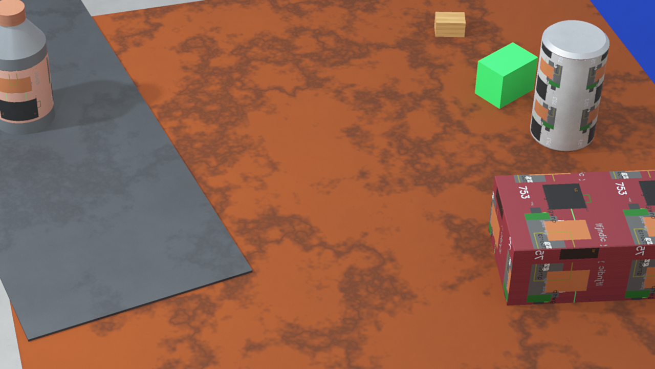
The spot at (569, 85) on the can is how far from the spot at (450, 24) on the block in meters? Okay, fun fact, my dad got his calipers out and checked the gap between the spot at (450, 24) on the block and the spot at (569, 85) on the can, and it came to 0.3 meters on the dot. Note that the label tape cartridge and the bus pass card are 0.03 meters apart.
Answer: 0.3 meters
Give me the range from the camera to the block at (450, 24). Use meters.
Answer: ~2.09 meters
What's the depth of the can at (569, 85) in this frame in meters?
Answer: ~1.84 meters
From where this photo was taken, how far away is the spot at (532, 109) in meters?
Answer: ~1.91 meters
